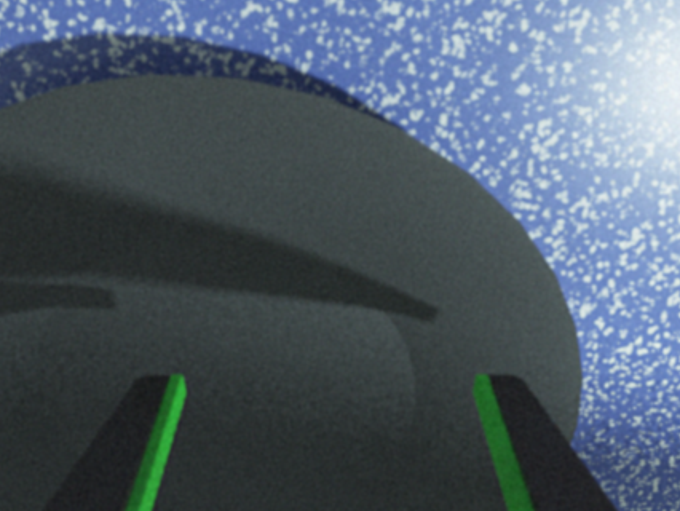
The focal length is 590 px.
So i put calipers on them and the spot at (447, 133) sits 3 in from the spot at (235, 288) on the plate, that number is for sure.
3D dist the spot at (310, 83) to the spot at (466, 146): 2 in.
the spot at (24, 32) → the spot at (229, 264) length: 3 in.
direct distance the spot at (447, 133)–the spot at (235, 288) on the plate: 3 in.
